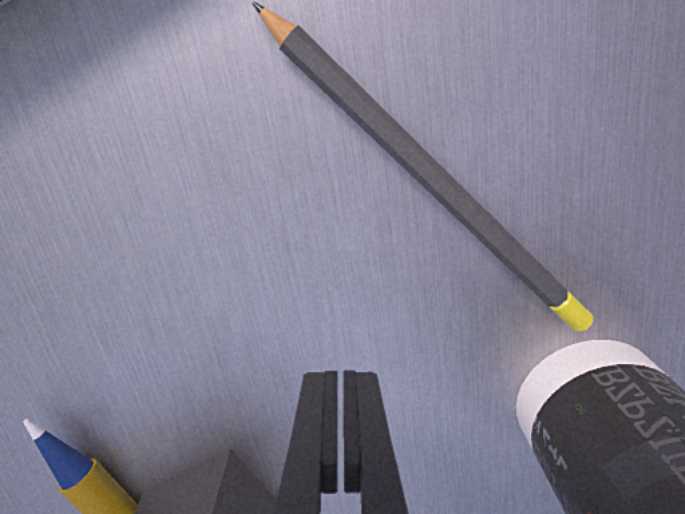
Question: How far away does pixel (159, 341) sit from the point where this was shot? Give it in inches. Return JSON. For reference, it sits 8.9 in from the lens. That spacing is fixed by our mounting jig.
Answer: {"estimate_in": 8.9}

